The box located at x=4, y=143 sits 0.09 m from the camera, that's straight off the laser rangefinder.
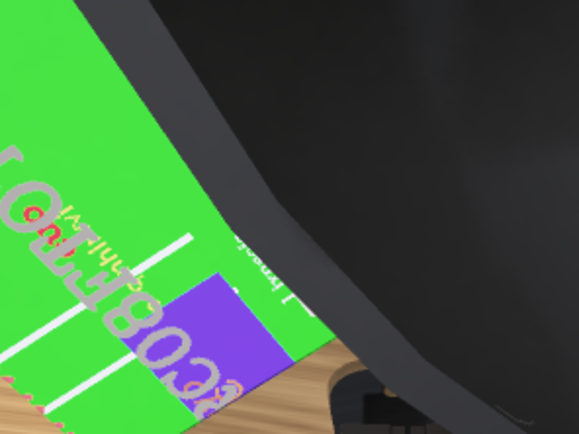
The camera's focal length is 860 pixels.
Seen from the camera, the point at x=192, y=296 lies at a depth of 0.1 m.
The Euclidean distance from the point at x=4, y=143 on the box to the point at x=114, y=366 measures 0.03 m.
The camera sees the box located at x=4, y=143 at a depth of 0.09 m.
